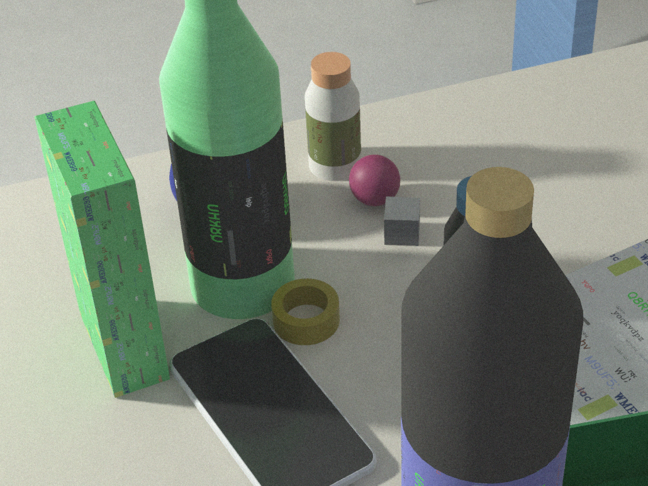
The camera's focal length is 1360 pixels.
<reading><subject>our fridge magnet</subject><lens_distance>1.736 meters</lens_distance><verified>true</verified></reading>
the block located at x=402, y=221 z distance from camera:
1.012 meters
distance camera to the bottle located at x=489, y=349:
0.621 meters
